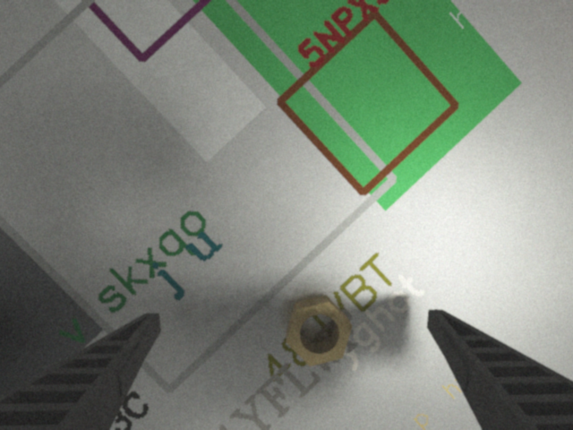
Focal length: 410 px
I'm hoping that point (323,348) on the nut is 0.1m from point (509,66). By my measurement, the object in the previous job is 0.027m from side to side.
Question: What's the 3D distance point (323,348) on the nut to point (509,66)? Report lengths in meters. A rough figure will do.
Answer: ~0.12m

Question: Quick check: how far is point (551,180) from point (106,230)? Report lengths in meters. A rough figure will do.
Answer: Around 0.16m.

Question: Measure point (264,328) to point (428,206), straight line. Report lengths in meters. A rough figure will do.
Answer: It's about 0.07m.

